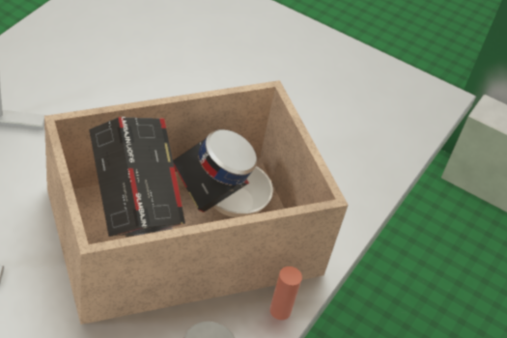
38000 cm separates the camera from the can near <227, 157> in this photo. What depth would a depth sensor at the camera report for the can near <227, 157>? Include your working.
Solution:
38000 cm can't be right, so I'll go by the picture.
Actual size ≈ 8.2 cm
Endpoints: (204, 140), (249, 174)
Size in pixels = √((249 − 204)² + (174 − 140)²) = 56 px
Focal length ≈ 880 px
Depth = focal length × actual size / size in pixels = 880 × 8.2 / 56 = 128.9 cm
